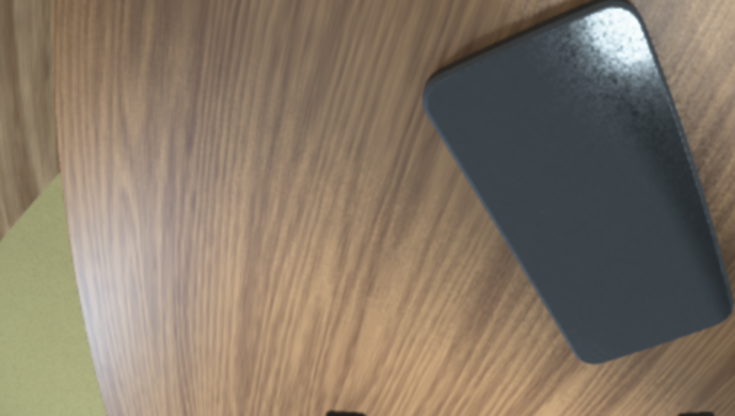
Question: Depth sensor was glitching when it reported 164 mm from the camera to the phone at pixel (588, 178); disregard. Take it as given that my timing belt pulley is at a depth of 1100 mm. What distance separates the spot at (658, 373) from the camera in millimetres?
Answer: approx. 256 mm

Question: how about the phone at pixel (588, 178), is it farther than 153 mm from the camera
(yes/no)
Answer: yes

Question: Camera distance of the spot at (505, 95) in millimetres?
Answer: approx. 178 mm

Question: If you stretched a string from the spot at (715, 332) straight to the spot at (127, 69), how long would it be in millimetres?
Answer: approx. 272 mm

